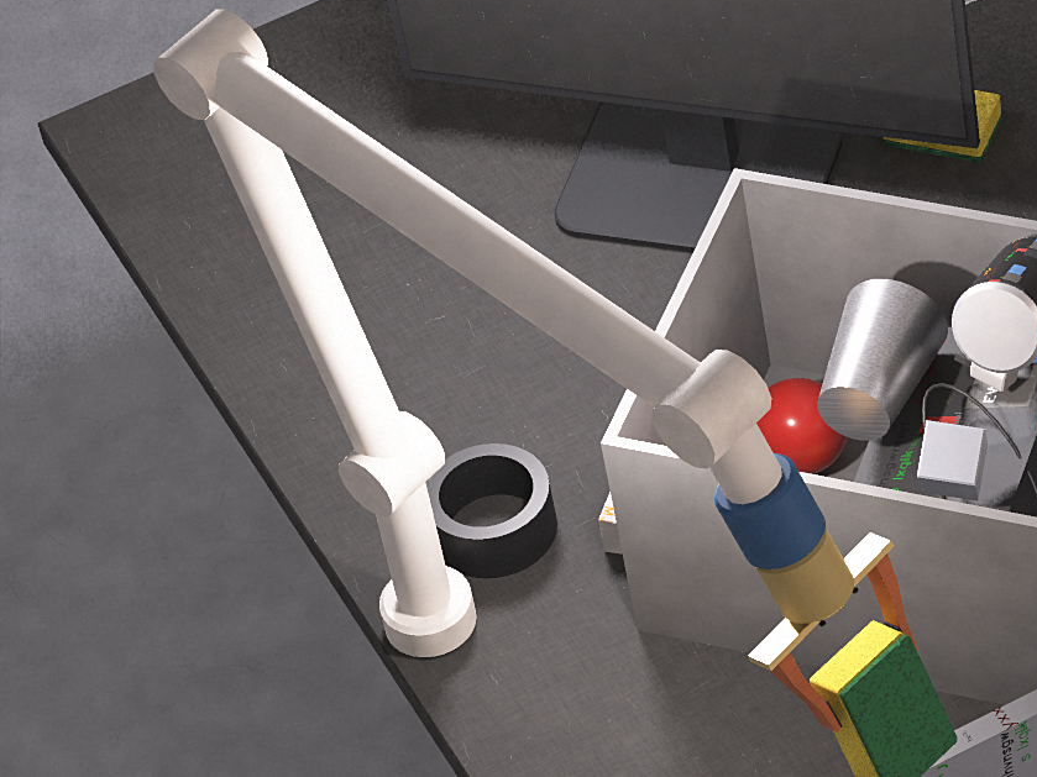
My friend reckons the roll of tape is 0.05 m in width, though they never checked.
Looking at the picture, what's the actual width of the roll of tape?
0.09 m
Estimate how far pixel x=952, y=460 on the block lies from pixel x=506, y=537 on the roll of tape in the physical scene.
0.41 m
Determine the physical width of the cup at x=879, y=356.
0.07 m
